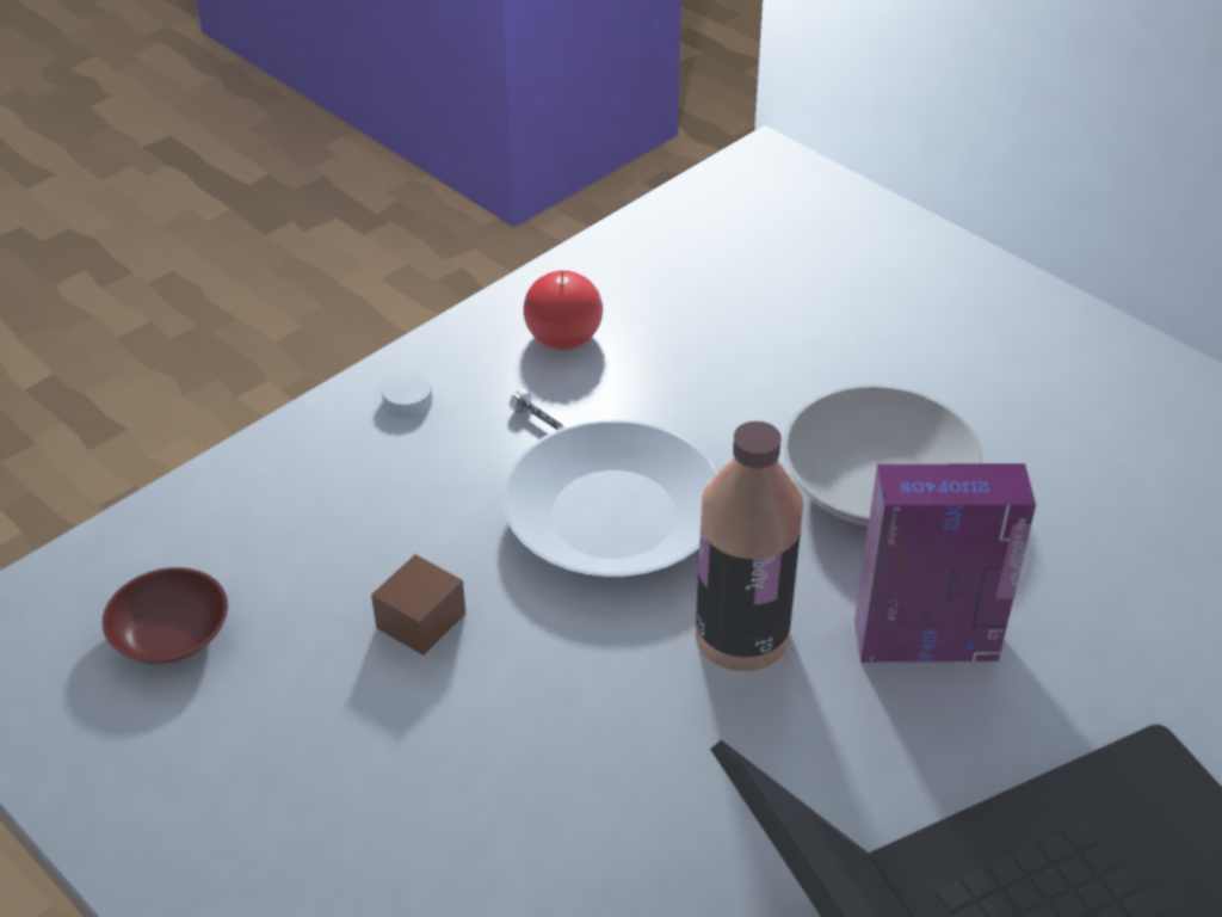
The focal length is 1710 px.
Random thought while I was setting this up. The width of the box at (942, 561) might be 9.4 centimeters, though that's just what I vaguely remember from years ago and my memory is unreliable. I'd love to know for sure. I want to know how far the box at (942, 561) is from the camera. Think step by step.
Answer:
Real size: about 10.2 cm
Edge pixels: (863, 562), (1022, 562)
Size in pixels = 1022 - 863 = 159 px
Depth = focal length * real size / size in pixels = 1710 * 10.2 / 159 = 109.7 cm
